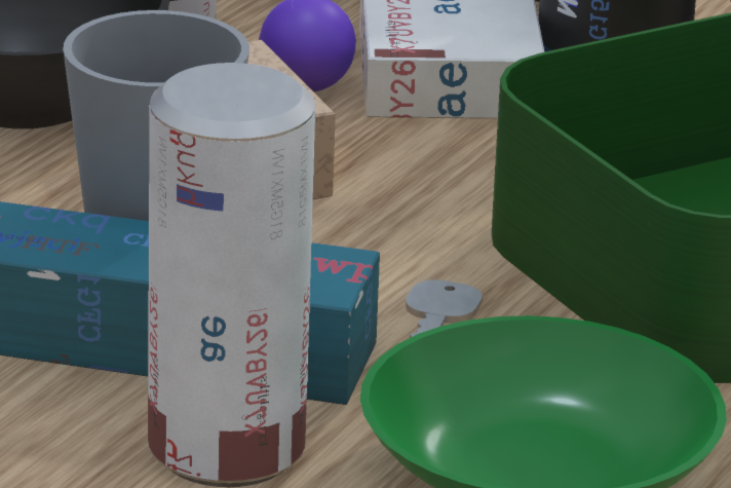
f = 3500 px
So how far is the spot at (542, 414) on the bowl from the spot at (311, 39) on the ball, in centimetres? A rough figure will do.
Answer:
27 centimeters
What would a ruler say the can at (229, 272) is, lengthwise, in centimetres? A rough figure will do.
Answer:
14 centimeters
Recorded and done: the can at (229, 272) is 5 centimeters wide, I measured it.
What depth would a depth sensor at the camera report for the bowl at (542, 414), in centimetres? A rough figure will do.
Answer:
115 centimeters
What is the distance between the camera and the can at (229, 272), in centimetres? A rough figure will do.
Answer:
108 centimeters
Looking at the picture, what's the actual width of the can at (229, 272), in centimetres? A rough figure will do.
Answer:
5 centimeters
